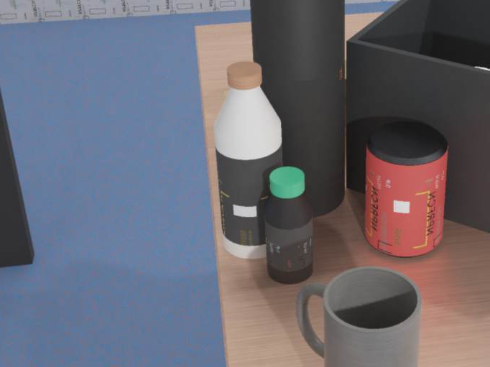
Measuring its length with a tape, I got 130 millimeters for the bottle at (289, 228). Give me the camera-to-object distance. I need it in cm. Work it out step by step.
True span = 13.0 cm (as stated)
Endpoints: (287, 166), (290, 283)
Apparent span = sqrt((290 - 287)^2 + (283 - 166)^2) = 117 px
Focal length: about 900 px
Depth = focal length * true span / apparent span = 900 * 13.0 / 117 = 100.0 cm
